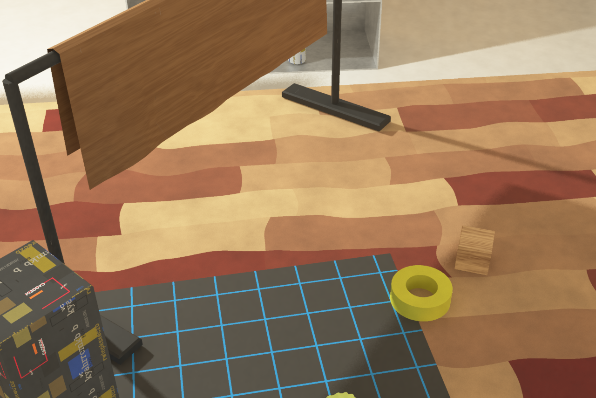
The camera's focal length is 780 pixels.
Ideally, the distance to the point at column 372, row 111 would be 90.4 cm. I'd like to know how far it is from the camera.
Its depth is about 105.5 cm.
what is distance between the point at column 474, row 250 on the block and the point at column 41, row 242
Around 47.2 cm.
